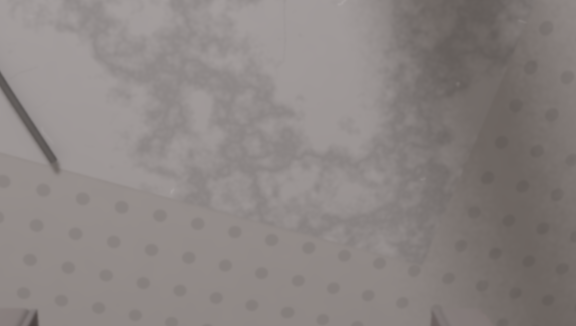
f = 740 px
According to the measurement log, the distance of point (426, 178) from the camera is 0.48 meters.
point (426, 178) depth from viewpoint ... 0.48 meters
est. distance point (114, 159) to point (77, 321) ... 0.12 meters
